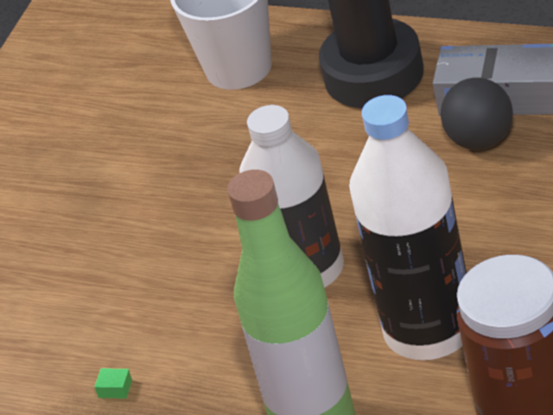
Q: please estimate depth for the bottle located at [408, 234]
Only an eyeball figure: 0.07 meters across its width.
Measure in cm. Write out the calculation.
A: True size ≈ 6.7 cm
Edge pixels: (360, 237), (456, 217)
Size in the image = √((456 − 360)² + (237 − 217)²) = 98 px
Focal length ≈ 2330 px
Distance from the camera = focal length × true size ÷ size in the image = 2330 × 6.7 ÷ 98 = 159.3 cm
